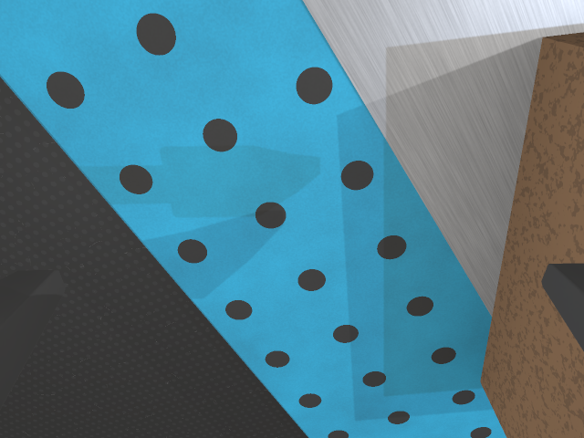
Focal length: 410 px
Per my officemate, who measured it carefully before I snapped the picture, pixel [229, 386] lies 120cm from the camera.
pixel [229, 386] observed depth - 120cm.
